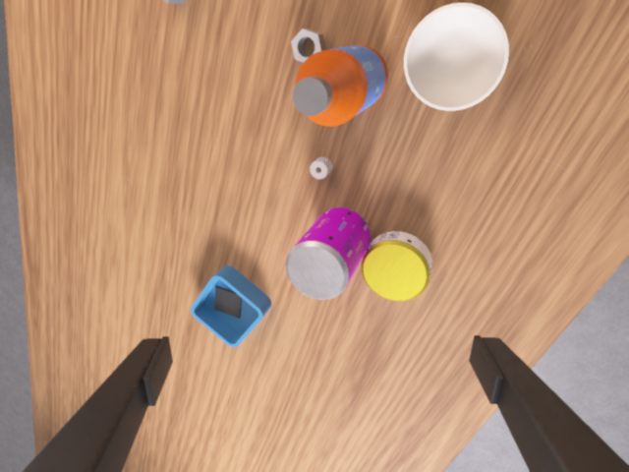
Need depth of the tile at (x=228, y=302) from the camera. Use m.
0.685 metres
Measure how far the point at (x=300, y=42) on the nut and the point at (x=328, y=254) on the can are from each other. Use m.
0.235 metres
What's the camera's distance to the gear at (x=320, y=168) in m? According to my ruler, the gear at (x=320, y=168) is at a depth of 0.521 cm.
About 0.521 metres, going by the photo. Is 0.521 cm a typo?
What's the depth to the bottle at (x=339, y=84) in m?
0.361 metres
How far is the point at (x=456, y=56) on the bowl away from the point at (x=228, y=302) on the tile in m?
0.471 metres
